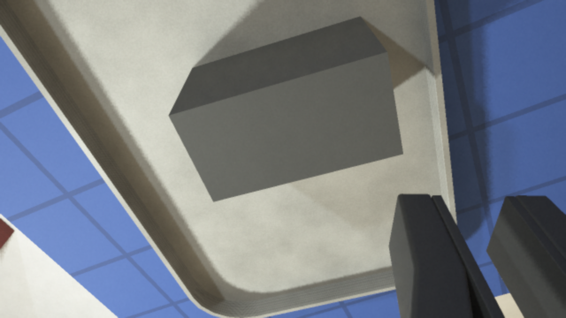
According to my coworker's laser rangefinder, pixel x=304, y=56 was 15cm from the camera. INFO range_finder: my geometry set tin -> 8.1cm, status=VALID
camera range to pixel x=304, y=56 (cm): 15
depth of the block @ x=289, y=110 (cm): 14.1
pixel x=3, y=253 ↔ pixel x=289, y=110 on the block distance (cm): 173.3
